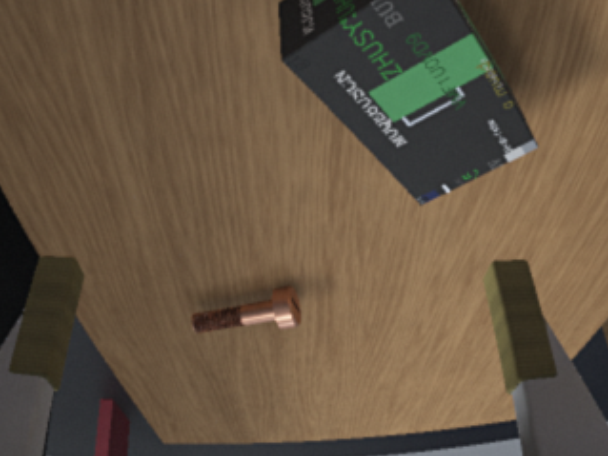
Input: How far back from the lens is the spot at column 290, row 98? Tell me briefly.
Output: Maybe 35 centimeters.
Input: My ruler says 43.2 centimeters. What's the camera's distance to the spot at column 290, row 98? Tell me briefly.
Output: 43.2 centimeters from the camera.
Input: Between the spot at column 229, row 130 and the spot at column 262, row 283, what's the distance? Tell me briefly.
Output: It comes to 23.1 centimeters.
